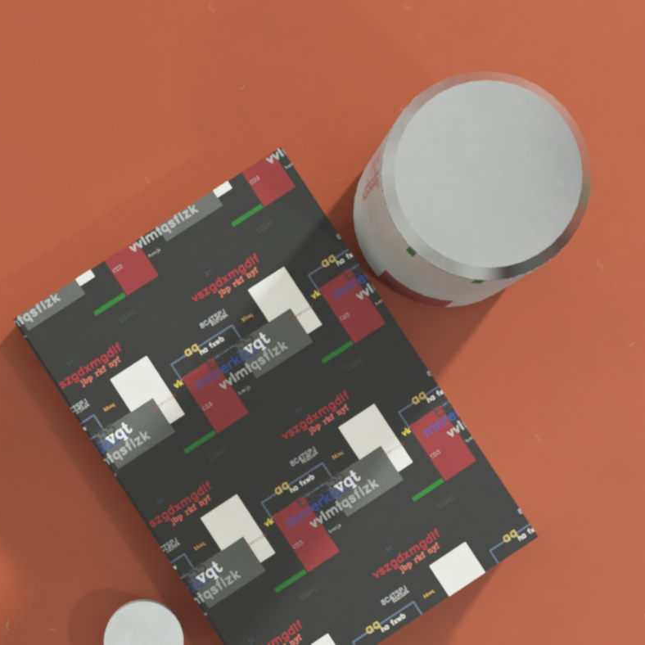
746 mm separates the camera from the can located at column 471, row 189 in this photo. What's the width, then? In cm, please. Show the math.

Distance = 74.6 cm, as given
Opposite edges: (387, 135), (560, 250)
Size in pixels = sqrt((560 - 387)^2 + (250 - 135)^2) = 208 px
Focal length ≈ 2140 px
True size = distance * size in pixels / focal length = 74.6 * 208 / 2140 = 7.3 cm
